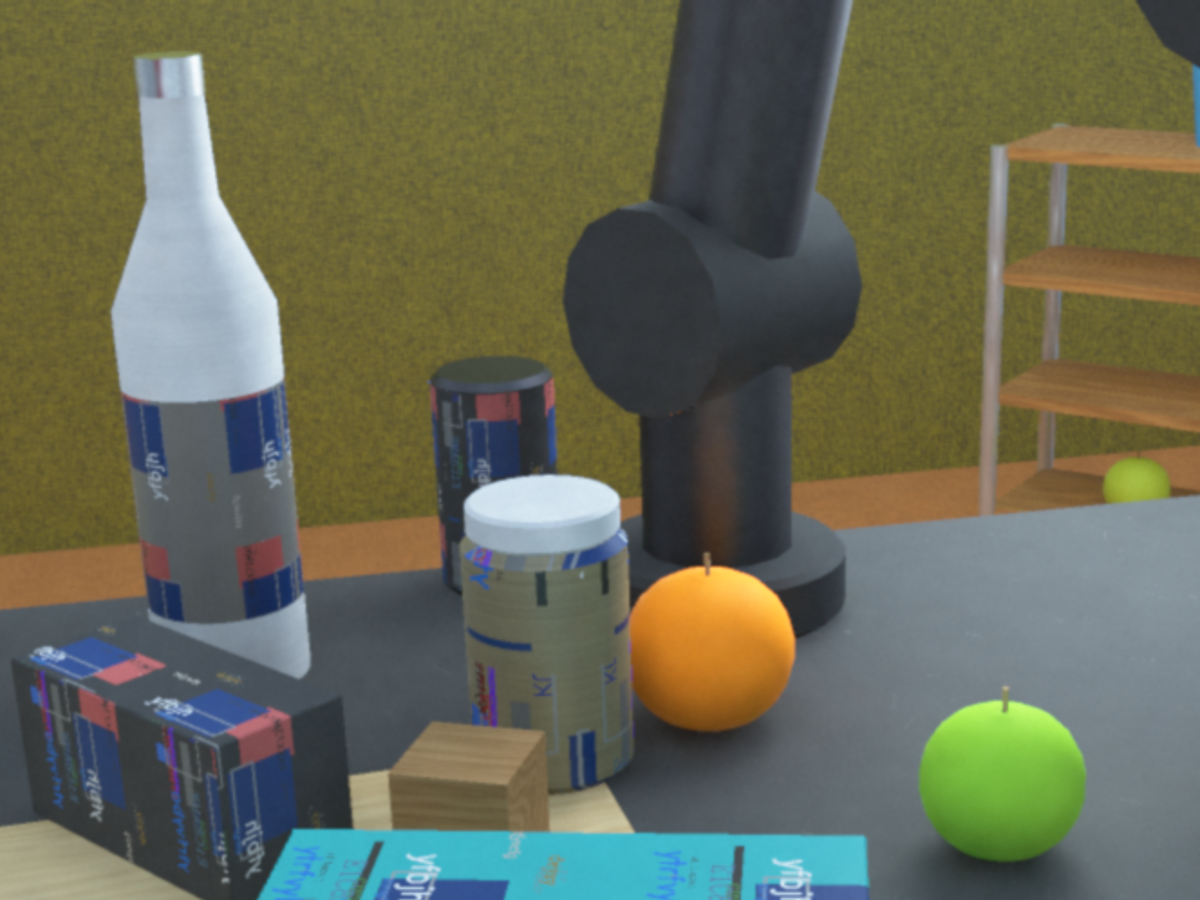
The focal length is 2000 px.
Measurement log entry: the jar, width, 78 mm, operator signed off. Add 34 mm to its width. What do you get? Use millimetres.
It works out to 112 mm.
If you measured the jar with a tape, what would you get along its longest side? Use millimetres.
155 mm.
